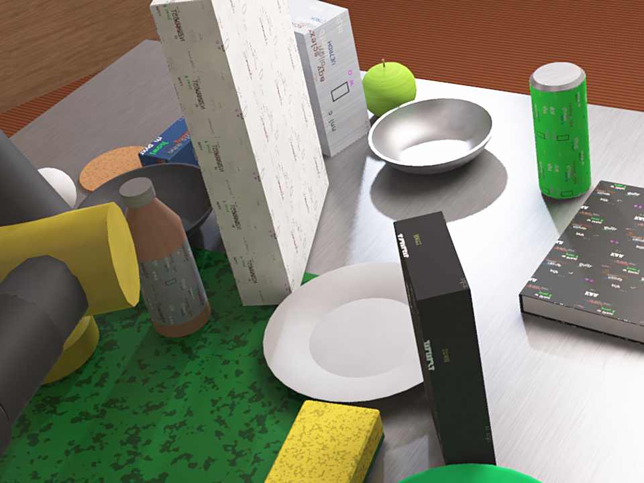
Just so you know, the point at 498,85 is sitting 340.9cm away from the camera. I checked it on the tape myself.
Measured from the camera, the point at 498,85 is 340.9cm away.
